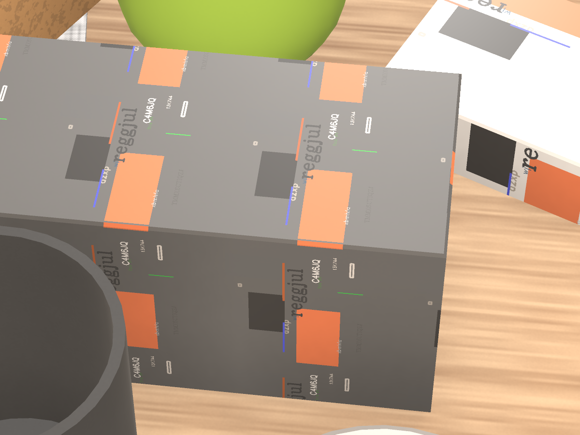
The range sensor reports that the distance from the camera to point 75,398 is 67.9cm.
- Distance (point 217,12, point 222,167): 11.9cm
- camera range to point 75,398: 67.9cm
